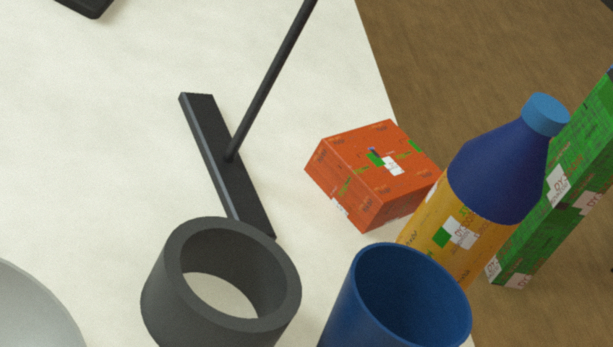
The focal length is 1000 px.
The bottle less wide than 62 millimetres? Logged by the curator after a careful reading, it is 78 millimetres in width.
nope

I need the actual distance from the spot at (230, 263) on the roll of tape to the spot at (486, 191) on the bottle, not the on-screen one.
about 224 millimetres

